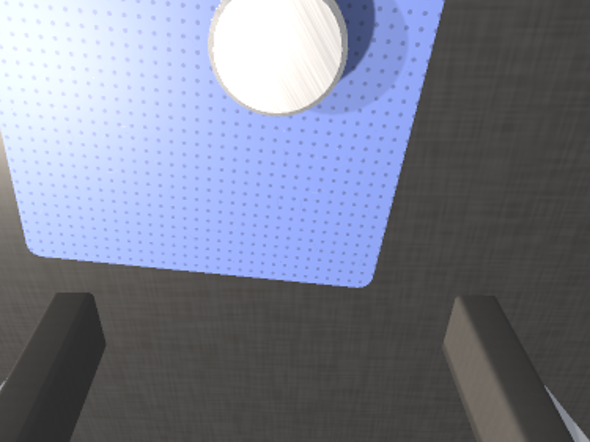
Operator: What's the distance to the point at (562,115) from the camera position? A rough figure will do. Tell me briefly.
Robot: Along the camera's viewing axis, the point at (562,115) is 0.36 m out.
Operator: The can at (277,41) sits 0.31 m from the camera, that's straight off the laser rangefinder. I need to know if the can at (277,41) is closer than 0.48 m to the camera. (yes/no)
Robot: yes
